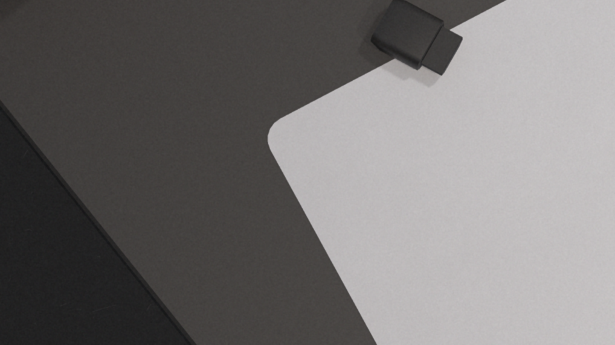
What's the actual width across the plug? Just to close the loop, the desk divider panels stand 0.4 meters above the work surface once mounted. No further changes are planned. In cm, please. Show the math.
Depth ≈ 164.0 cm
Opposite edges: (403, 63), (430, 13)
Size in pixels = √((430 - 403)² + (63 - 13)²) = 57 px
Focal length ≈ 3090 px
True size = depth · size in pixels / focal length = 164.0 · 57 / 3090 = 3.0 cm
